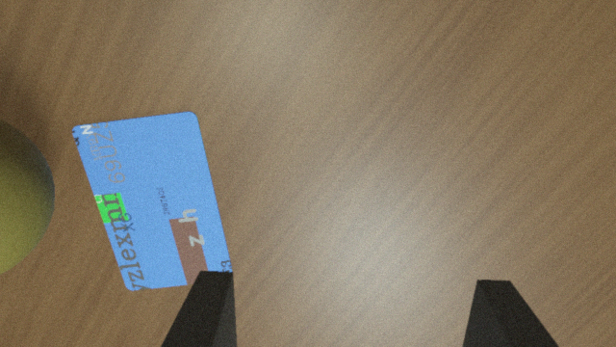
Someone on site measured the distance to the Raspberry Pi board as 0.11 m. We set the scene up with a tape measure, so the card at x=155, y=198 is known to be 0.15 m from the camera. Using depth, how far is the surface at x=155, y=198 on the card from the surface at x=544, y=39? 0.13 m
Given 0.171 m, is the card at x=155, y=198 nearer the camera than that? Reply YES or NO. YES
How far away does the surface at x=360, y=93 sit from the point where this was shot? 0.137 m
